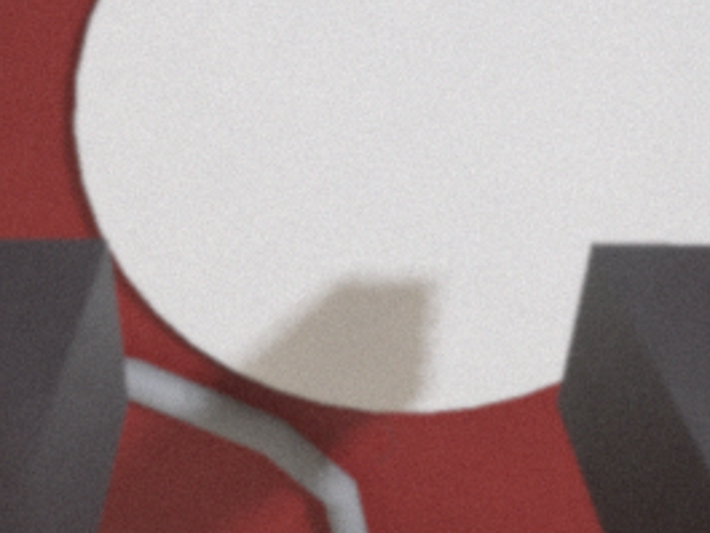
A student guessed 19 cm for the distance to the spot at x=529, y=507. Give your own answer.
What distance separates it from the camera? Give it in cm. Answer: The spot at x=529, y=507 sits about 17 cm away.
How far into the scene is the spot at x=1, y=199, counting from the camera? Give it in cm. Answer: Roughly 13 cm.
